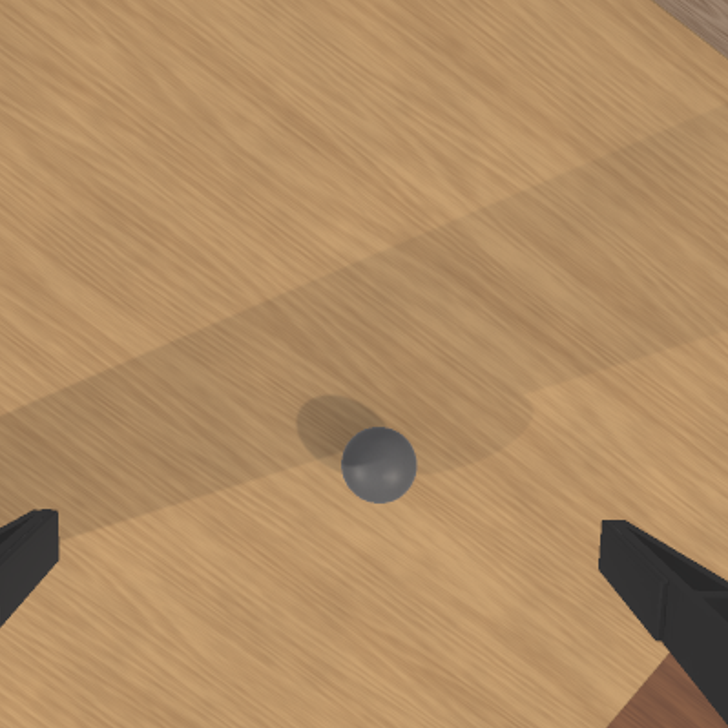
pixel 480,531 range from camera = 41.4 cm.
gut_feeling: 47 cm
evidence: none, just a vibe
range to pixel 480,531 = 41.4 cm.
